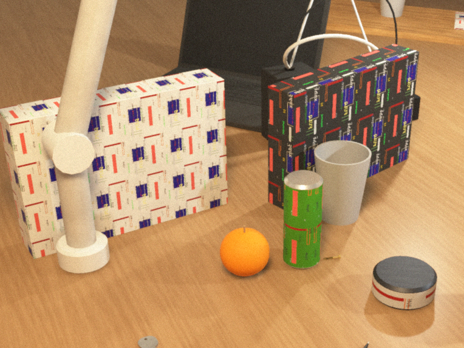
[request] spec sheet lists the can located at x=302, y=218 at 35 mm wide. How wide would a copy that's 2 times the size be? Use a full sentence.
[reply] That would be 70 mm.
